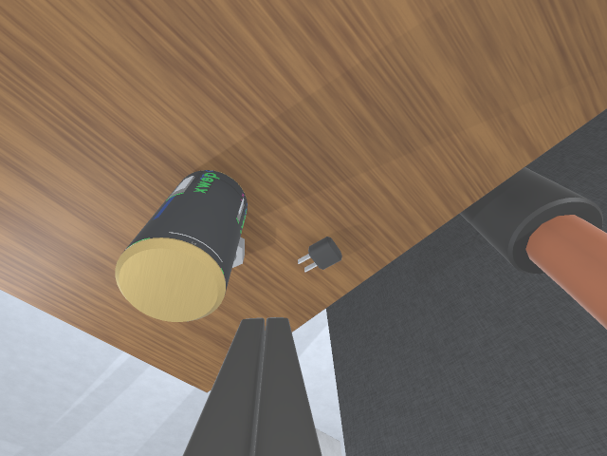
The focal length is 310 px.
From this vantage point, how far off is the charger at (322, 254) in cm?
30.8 cm

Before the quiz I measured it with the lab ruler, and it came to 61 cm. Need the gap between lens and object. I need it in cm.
61 cm

